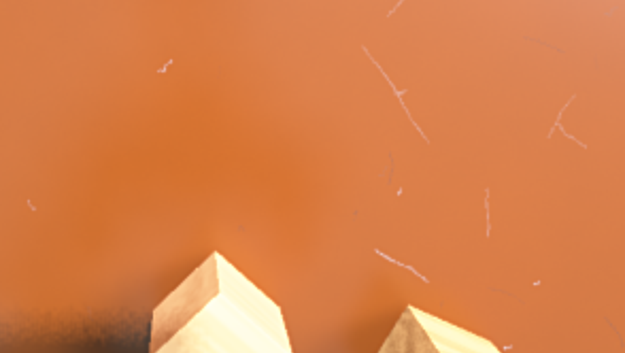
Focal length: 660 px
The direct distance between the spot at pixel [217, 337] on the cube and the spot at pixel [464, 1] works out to 9.3 centimeters.
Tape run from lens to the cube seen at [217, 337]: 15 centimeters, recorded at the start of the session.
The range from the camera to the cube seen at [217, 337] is 15 centimeters.
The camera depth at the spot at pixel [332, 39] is 15.9 centimeters.
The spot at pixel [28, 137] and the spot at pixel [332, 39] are 7.6 centimeters apart.
